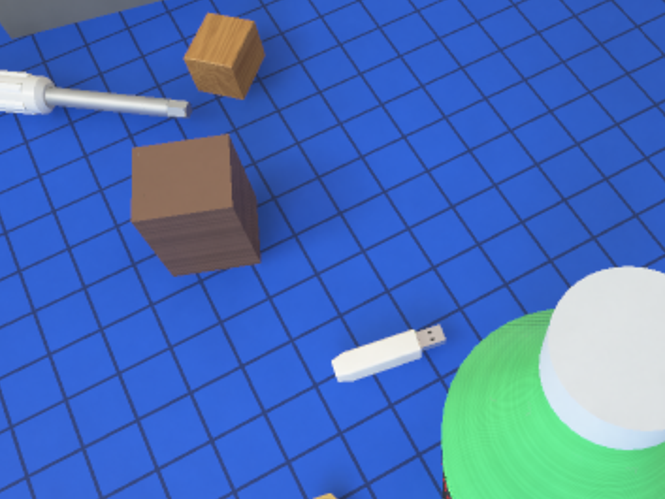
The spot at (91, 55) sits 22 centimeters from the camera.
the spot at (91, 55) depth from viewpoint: 22 centimeters.
